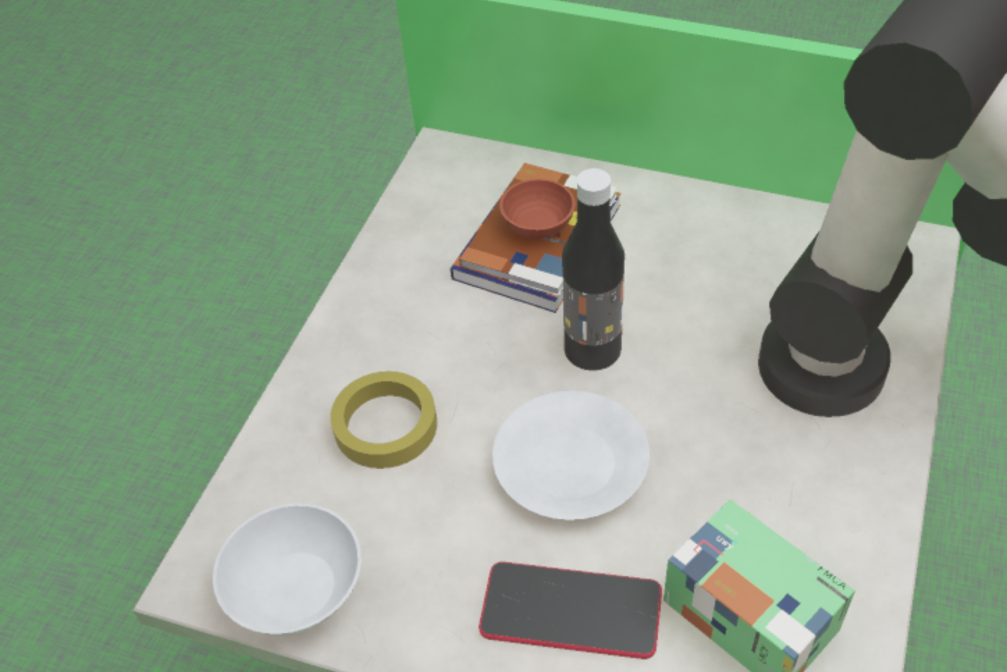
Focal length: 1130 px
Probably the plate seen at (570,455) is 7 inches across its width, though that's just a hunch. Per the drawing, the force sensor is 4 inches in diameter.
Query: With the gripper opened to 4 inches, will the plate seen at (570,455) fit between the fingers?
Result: nope
